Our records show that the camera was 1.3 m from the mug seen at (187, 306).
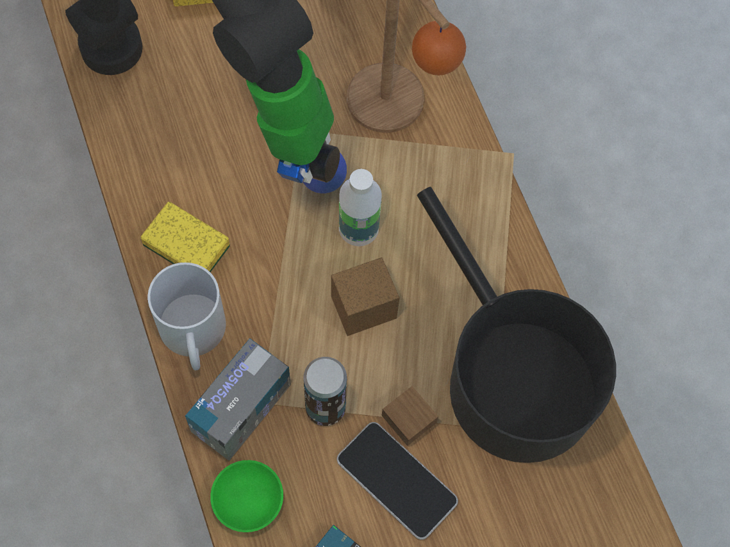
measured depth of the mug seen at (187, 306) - 1.3 m
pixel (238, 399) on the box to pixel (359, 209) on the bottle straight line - 0.22 m
